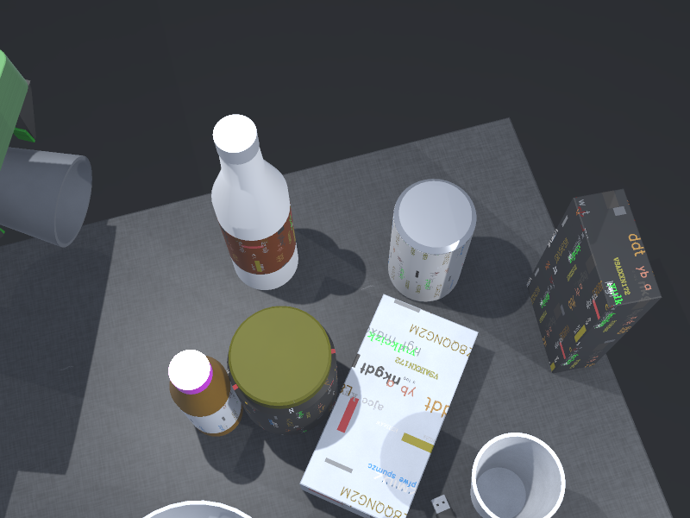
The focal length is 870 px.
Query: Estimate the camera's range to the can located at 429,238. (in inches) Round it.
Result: Roughly 27 inches.
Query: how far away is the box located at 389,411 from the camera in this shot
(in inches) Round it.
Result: Roughly 28 inches.
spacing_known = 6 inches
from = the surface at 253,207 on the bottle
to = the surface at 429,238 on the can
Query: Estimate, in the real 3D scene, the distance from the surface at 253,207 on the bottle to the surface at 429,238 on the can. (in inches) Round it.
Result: 6 inches.
